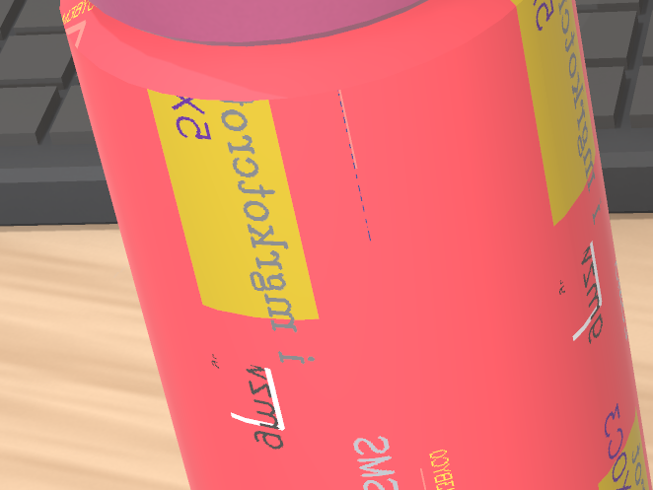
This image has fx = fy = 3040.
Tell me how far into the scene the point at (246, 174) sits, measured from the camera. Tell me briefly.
The depth of the point at (246, 174) is 385 millimetres.

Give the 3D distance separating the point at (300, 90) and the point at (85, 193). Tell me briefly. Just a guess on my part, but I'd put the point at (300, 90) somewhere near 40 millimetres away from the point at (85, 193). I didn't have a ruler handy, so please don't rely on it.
The distance from the point at (300, 90) to the point at (85, 193) is 215 millimetres.

